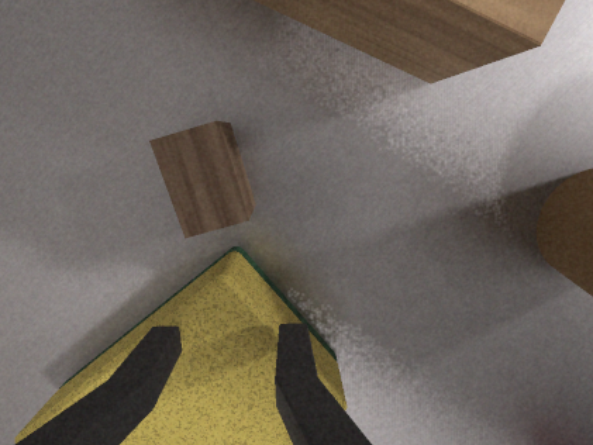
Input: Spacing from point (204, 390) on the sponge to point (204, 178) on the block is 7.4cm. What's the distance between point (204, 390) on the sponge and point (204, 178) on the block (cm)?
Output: 7.4cm
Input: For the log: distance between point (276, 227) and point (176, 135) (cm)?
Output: 5.5cm
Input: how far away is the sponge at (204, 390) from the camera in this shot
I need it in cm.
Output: 13cm
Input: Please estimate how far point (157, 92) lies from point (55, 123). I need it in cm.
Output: 4.1cm
